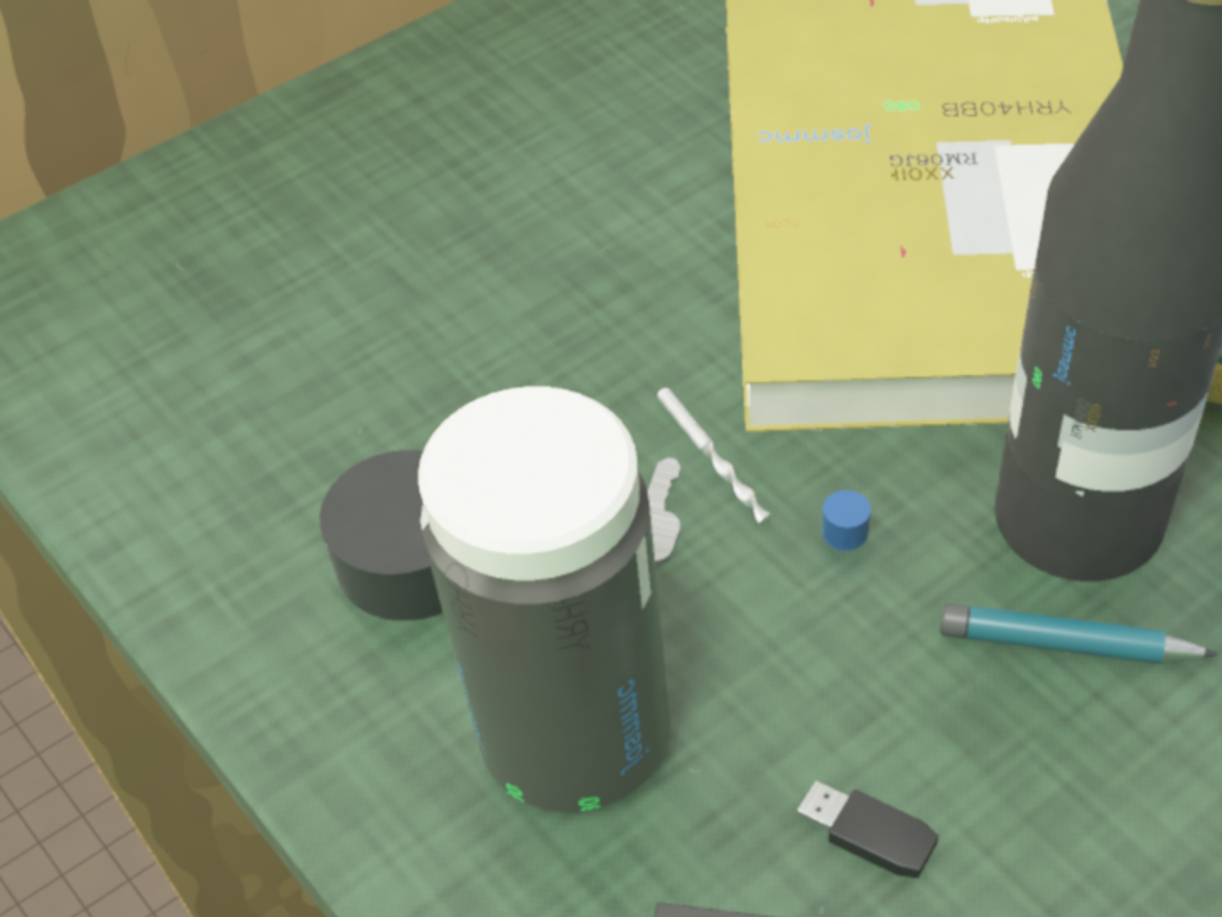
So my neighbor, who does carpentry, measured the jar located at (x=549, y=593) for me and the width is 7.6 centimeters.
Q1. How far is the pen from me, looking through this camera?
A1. 74.7 centimeters

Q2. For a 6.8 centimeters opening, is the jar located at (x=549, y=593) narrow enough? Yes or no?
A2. No

